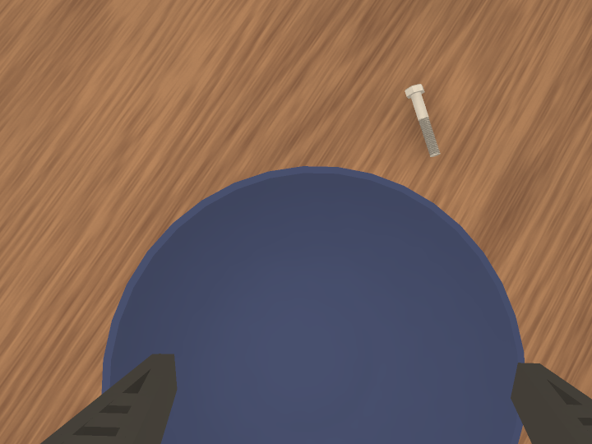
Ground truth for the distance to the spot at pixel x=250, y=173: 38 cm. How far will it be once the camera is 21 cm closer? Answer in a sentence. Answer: That would be 17 cm.
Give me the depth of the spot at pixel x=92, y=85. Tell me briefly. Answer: 37.7 cm.
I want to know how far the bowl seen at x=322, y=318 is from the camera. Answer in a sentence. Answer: The depth is 36.5 cm.
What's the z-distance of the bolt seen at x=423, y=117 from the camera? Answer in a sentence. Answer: It's 39 cm away.
